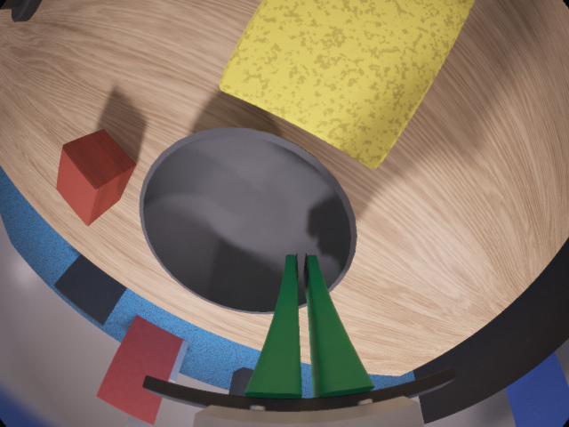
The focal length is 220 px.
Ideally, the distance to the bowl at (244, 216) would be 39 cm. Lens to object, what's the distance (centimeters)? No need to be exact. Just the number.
14
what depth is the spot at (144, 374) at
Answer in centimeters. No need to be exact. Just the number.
142
